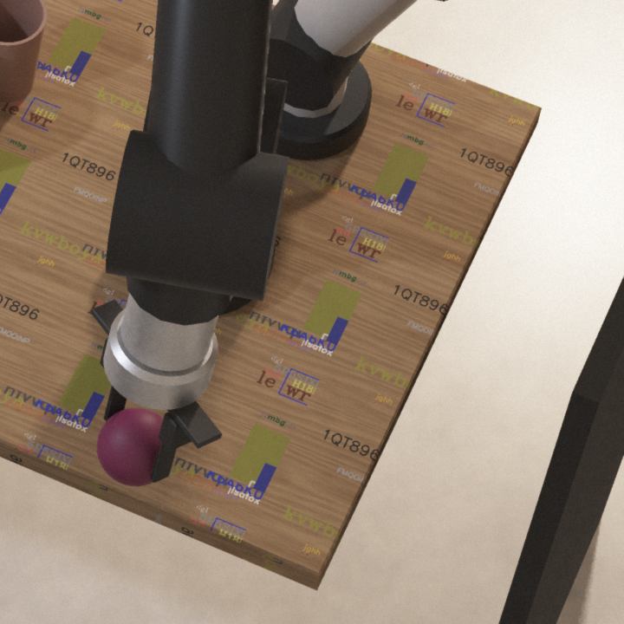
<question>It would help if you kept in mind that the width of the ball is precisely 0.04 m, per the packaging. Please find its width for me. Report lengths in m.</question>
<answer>0.04</answer>
